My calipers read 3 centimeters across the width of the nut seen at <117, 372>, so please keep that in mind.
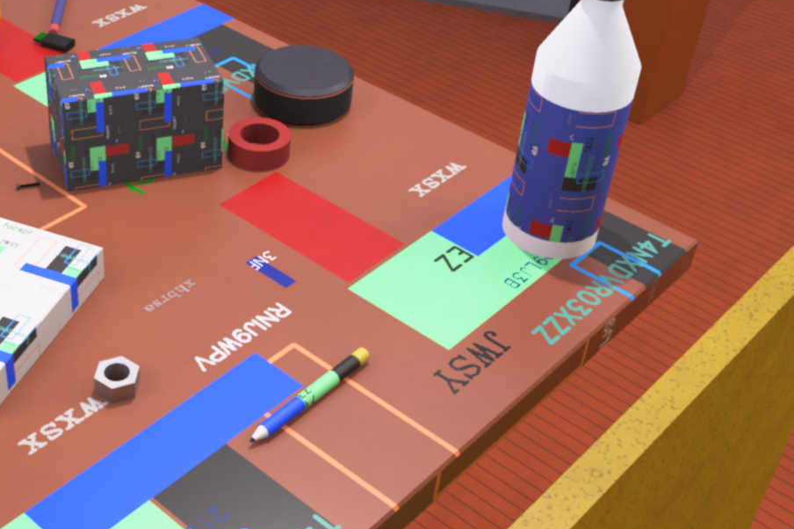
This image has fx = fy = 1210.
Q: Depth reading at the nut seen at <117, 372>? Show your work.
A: Actual size = 3.0 cm (given)
Edge pixels: (94, 380), (139, 380)
Apparent size = 139 − 94 = 45 px
Depth = focal length × actual size / apparent size = 1210 × 3.0 / 45 = 80.7 cm
